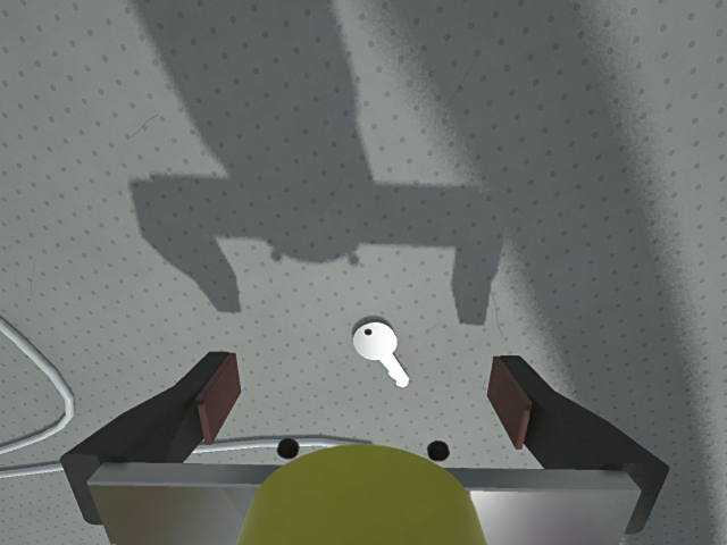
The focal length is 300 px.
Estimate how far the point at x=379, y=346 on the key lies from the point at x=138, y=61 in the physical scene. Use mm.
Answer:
159
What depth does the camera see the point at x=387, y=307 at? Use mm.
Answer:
151
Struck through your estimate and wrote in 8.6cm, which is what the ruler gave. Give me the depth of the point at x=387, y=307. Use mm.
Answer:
86
